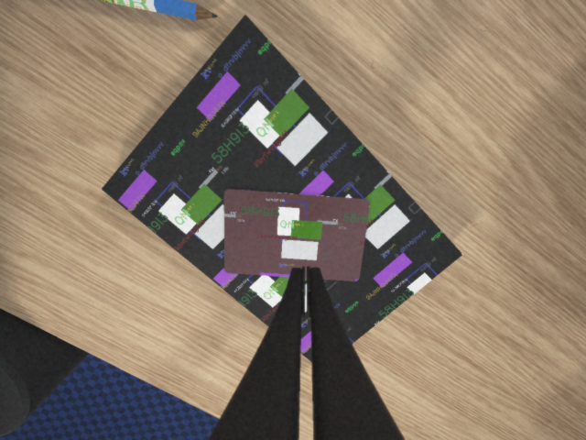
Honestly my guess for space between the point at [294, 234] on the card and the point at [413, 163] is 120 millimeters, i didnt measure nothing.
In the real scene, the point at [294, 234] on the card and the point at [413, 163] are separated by 86 millimeters, point to point.
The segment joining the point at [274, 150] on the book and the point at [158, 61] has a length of 81 millimeters.
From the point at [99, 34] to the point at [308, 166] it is 134 millimeters.
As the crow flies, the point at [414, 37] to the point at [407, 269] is 135 millimeters.
